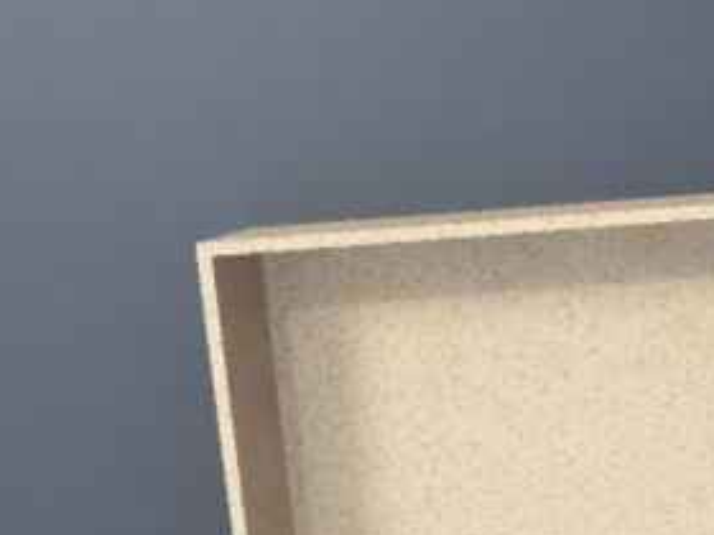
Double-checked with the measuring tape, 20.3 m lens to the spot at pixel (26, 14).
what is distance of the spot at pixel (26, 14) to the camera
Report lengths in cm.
It looks closer to 20.3 centimeters, so I'd double-check that 20.3 m.

